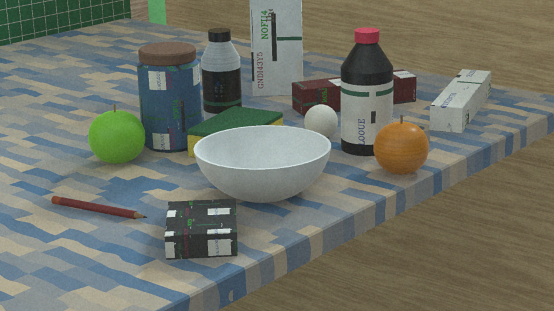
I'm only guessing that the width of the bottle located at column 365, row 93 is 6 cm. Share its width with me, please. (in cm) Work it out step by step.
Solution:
Distance ≈ 130.5 cm
Opposite edges: (340, 91), (393, 91)
Size in the image = 393 − 340 = 53 px
Focal length ≈ 1090 px
Real size = distance × size in the image / focal length = 130.5 × 53 / 1090 = 6.3 cm
